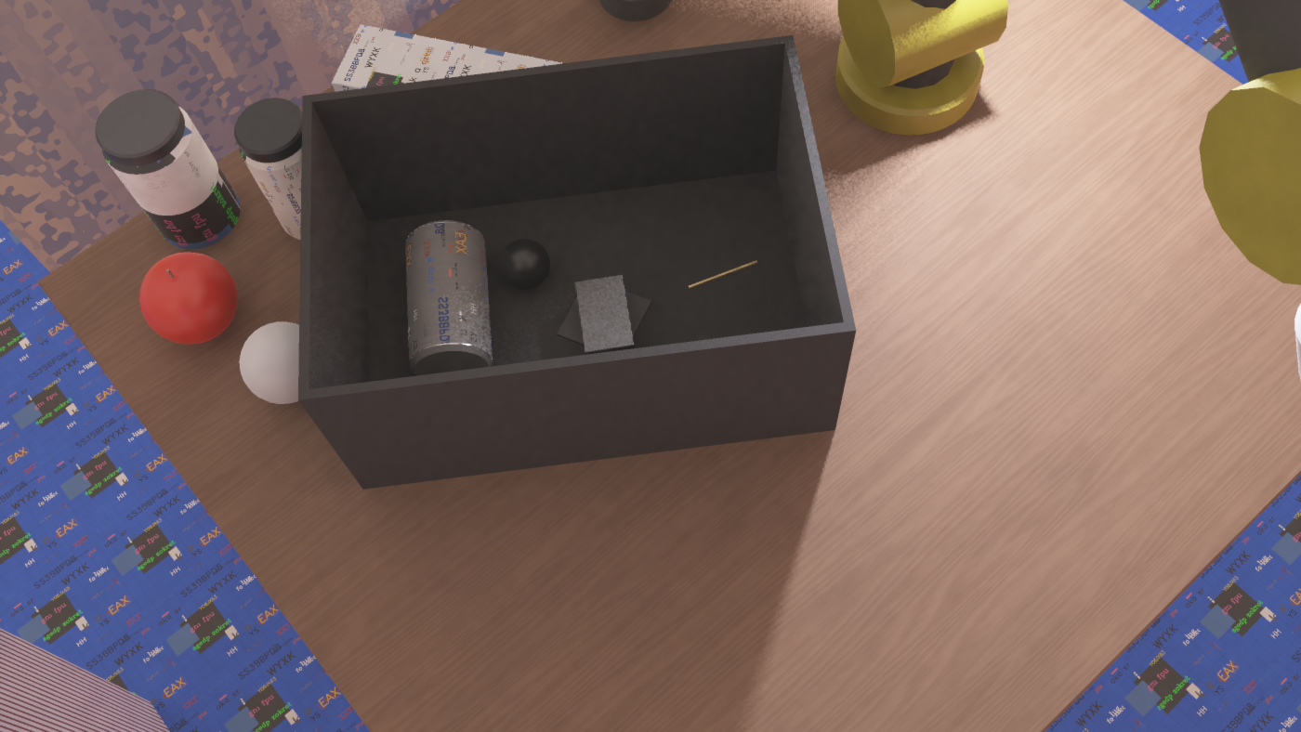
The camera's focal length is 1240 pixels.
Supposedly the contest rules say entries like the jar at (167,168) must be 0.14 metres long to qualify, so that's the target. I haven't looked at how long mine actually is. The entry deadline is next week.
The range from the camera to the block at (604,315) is 1.009 metres.
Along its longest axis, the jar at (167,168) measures 0.146 metres.
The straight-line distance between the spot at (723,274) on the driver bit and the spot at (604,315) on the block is 0.115 metres.
